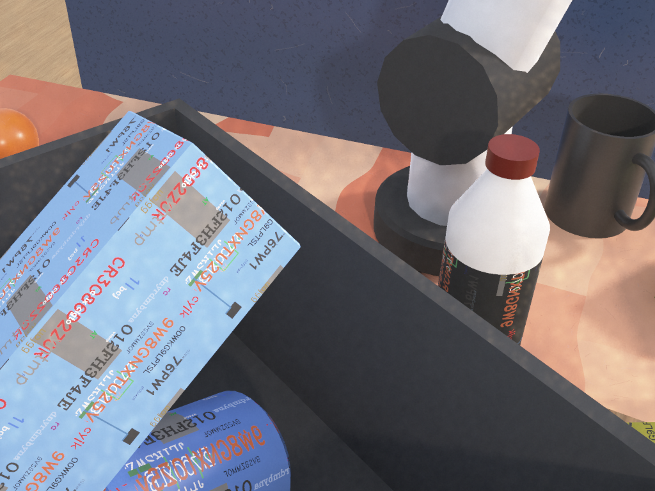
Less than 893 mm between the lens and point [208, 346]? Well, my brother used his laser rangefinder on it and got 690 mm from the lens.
yes
